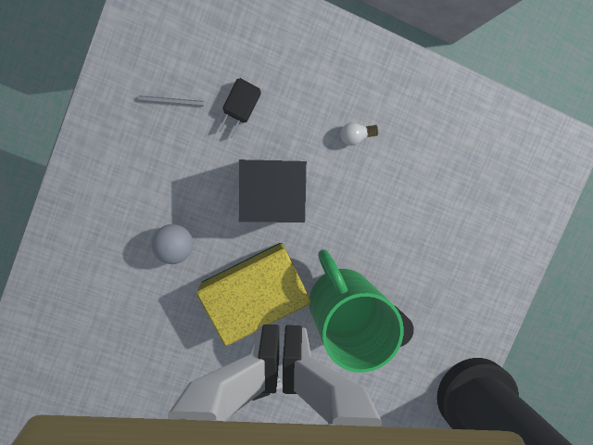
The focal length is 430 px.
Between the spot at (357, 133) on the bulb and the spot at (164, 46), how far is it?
about 8.2 inches
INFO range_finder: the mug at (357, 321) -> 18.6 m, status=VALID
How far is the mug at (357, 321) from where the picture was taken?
It looks closer to 18.6 inches, so I'd double-check that 18.6 m.
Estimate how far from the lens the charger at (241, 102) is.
about 16.5 inches
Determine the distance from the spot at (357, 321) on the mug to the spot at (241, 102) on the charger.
about 10.3 inches
